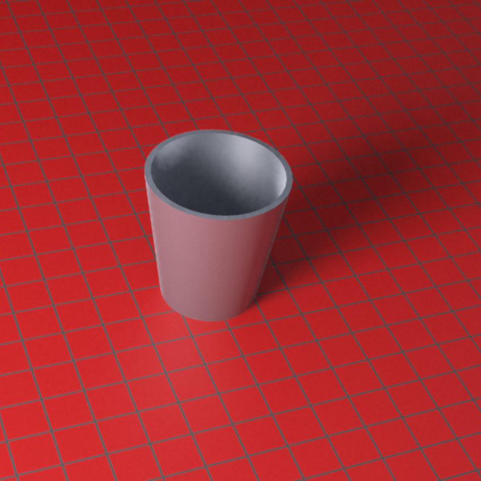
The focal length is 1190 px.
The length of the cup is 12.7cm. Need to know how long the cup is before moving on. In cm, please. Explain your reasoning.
Actual span = 12.7 cm (as stated)
No estimate is needed, so the answer is 12.7 cm.
